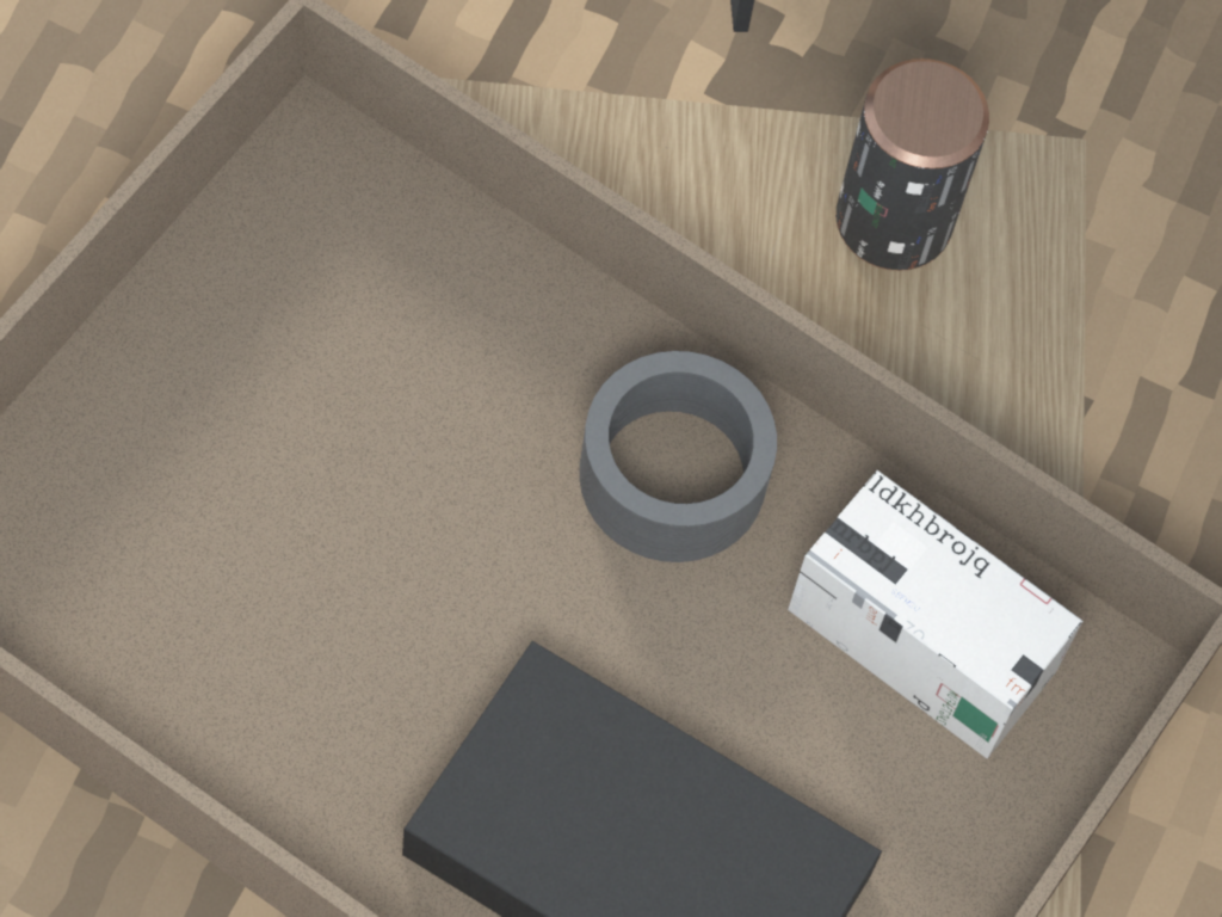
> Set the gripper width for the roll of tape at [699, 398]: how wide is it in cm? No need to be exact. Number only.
10
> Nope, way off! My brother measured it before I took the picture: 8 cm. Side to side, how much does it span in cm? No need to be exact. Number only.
8
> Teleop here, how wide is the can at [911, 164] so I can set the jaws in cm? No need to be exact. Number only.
5
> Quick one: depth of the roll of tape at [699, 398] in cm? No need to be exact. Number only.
147
